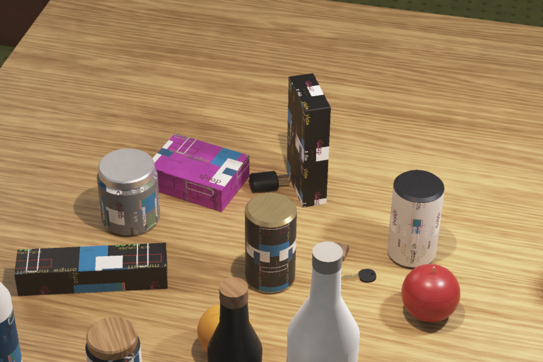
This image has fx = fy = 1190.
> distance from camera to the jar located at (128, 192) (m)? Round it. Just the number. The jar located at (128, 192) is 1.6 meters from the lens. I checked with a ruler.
1.6
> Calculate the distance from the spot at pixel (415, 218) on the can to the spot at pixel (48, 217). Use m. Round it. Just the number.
0.5
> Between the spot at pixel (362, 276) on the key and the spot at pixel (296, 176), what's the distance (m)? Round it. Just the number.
0.2
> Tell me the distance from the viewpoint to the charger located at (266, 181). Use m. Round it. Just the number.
1.7
